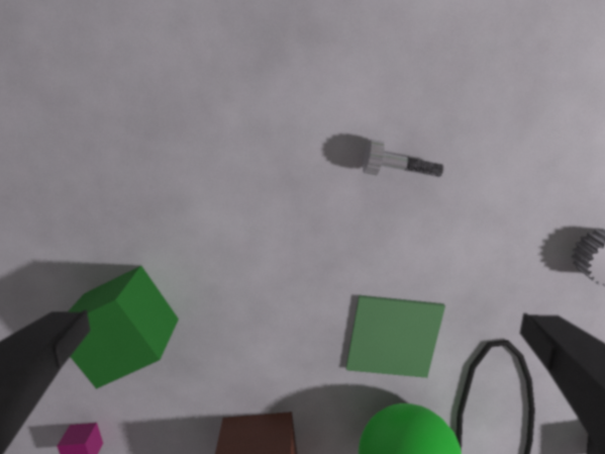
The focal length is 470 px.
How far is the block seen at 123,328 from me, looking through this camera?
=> 0.26 m
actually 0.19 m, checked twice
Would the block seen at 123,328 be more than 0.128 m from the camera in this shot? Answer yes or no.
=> Yes
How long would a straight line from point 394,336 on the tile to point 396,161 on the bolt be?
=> 0.087 m
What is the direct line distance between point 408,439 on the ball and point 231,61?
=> 0.176 m
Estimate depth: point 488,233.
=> 0.21 m
